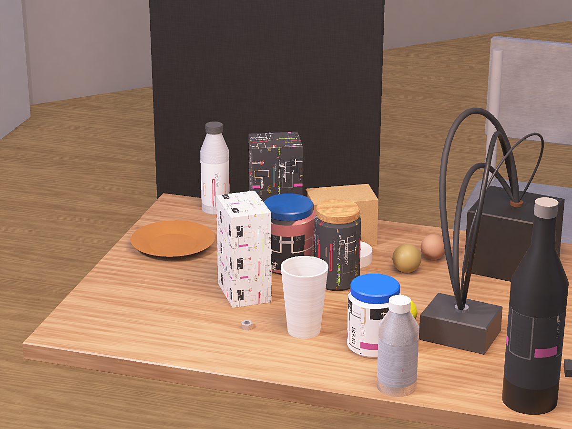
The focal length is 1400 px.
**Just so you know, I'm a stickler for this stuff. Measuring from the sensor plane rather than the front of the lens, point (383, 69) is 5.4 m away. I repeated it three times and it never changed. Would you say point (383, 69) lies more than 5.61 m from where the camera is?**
No

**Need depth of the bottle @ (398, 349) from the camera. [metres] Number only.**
1.74

